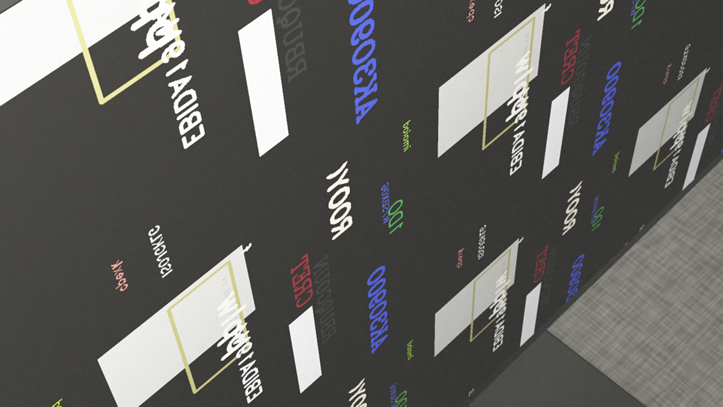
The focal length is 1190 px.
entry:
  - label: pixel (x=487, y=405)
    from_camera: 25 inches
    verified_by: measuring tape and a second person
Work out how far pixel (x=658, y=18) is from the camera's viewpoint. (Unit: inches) It's 18 inches away.
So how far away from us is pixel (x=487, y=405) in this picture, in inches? 25 inches from the camera.
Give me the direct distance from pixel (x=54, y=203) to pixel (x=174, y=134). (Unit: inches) I get 1.3 inches.
